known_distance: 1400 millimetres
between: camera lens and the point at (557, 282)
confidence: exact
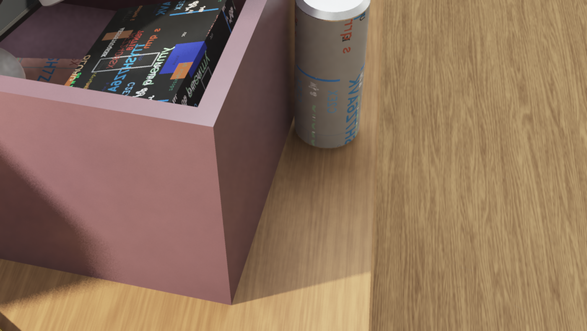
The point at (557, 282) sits 1400 millimetres from the camera.
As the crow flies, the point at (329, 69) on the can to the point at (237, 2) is 176 millimetres.
